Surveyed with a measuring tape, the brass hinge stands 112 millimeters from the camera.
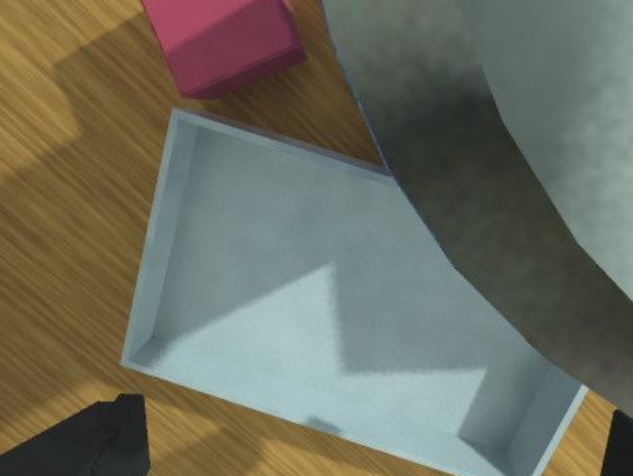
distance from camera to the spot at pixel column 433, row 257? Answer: 139 millimeters
